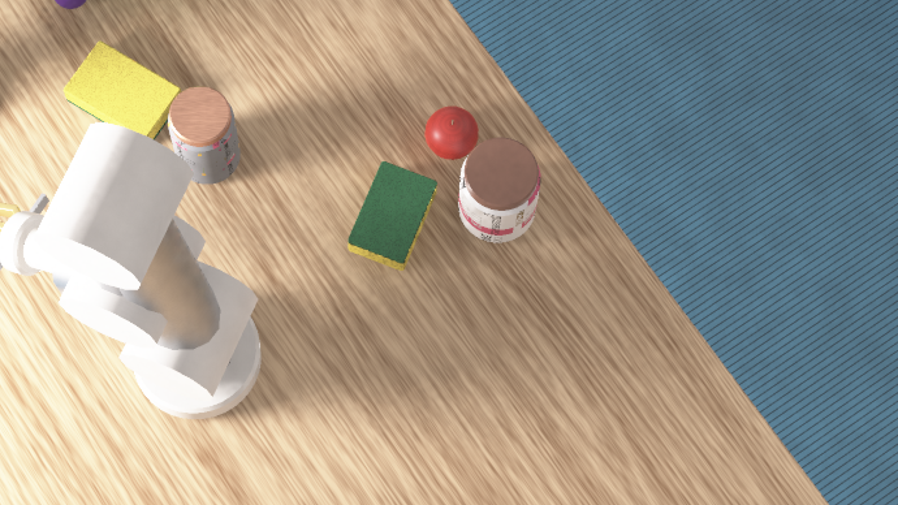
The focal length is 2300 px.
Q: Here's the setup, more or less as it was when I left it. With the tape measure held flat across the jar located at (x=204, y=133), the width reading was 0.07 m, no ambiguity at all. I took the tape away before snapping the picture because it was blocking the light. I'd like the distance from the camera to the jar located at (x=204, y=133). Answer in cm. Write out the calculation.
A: True size ≈ 7.0 cm (your figure)
Edges: (172, 143), (235, 127)
Apparent size = √((235 − 172)² + (143 − 127)²) = 65 px
Distance = focal length × true size ÷ apparent size = 2300 × 7.0 ÷ 65 = 247.7 cm
